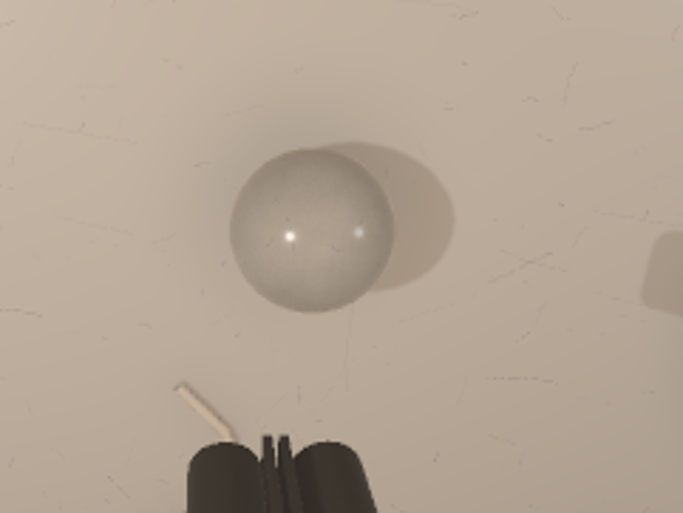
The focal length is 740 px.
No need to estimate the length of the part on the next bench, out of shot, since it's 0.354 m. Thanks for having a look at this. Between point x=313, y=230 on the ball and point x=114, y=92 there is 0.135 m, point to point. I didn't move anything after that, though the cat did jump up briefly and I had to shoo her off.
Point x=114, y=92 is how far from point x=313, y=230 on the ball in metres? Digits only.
0.135
